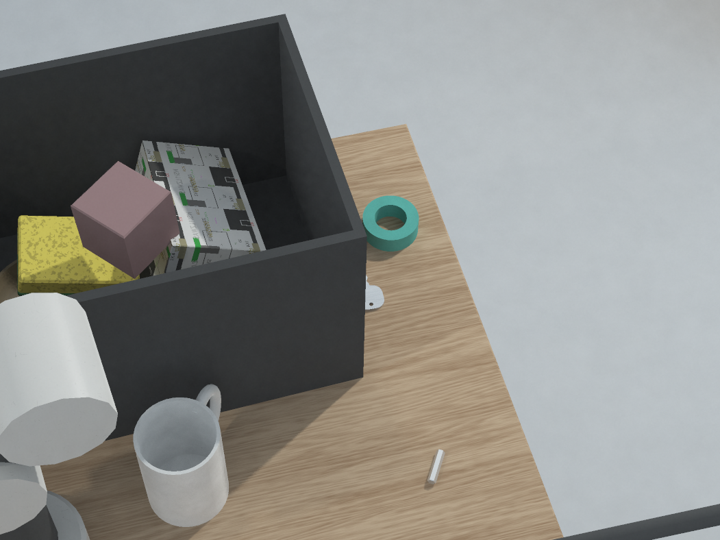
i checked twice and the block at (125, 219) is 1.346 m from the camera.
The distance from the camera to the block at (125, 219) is 1.346 m.
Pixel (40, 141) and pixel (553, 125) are 1.711 m apart.
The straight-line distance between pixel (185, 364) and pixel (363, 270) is 0.218 m.
